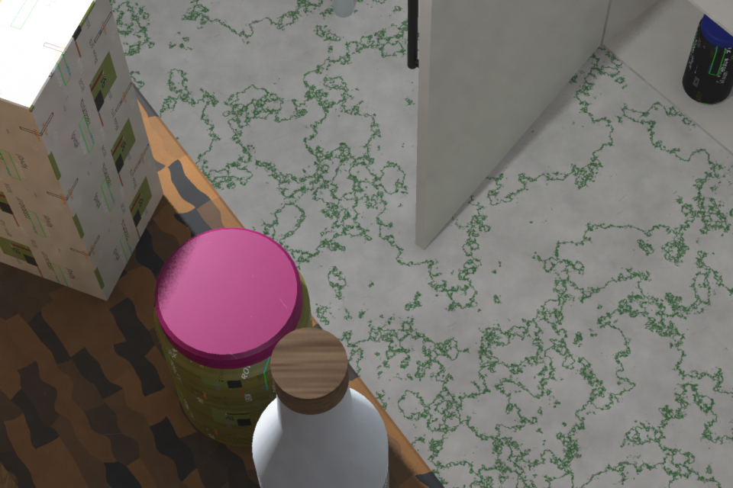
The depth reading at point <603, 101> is 2.03 metres.
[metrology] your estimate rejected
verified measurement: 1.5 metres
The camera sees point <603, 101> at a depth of 1.5 metres.
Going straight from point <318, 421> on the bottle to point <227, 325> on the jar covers 0.09 metres.
